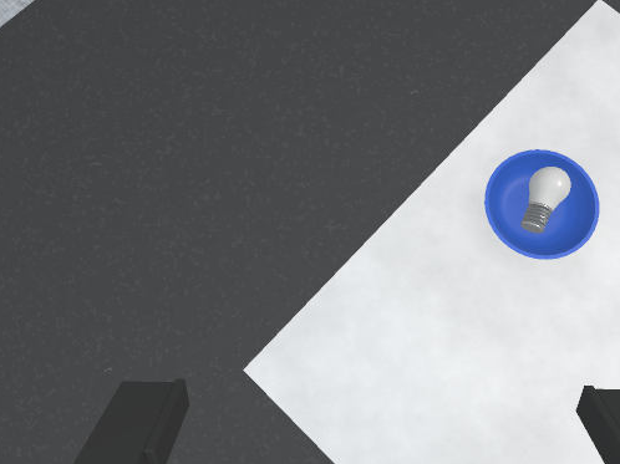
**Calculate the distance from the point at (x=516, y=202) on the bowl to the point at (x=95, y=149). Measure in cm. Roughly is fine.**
33

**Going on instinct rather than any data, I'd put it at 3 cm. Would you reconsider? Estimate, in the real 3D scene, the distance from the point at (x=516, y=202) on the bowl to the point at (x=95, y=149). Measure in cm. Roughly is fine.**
33

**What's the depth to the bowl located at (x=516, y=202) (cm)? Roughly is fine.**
35

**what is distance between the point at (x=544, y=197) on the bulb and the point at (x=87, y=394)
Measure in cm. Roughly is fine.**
36

